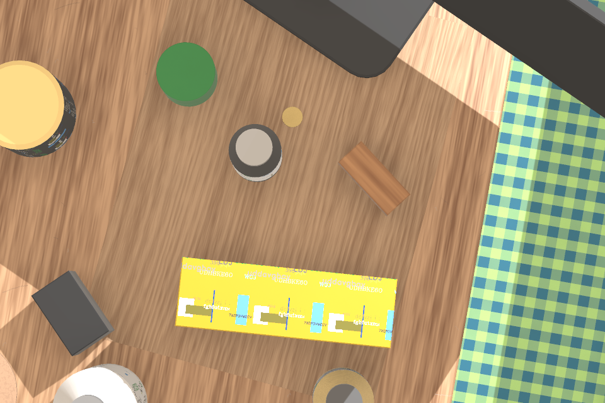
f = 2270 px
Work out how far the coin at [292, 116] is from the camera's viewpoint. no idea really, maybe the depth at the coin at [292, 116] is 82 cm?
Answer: Roughly 198 cm.
